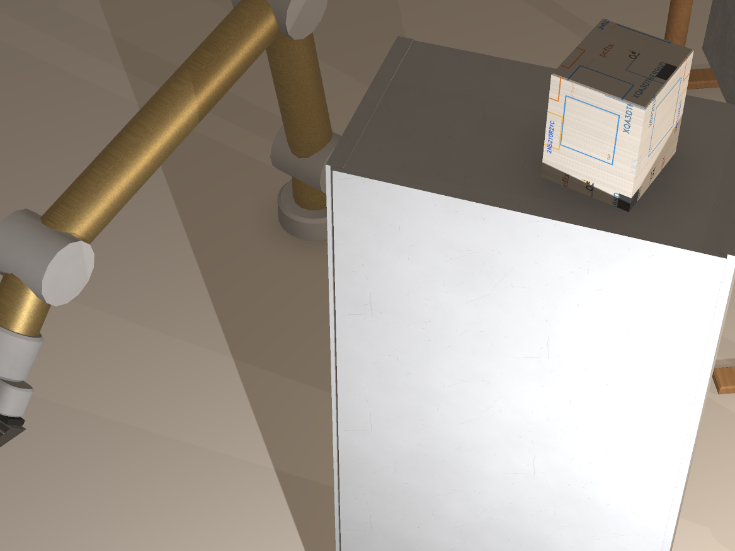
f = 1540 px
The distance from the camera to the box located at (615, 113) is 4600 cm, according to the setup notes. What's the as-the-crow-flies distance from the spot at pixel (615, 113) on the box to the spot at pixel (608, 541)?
38.9 cm.

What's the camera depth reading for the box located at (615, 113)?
That 4600 cm doesn't fit this picture. I'd estimate 93.8 cm.

